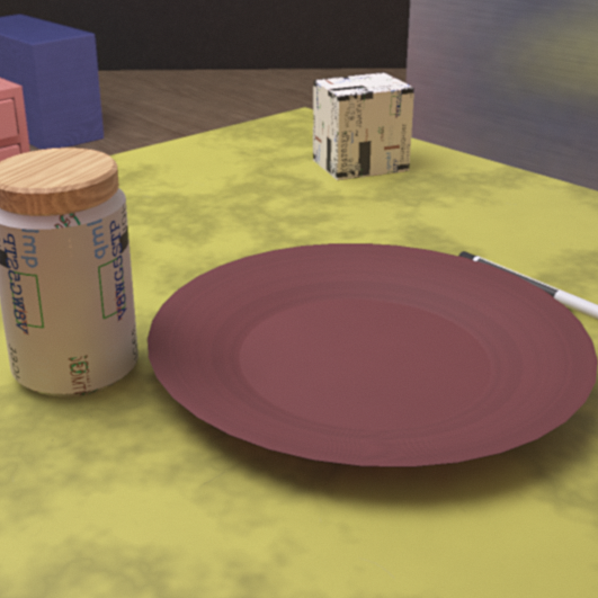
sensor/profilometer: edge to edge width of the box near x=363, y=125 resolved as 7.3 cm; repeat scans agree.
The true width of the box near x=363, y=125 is 7.3 cm.
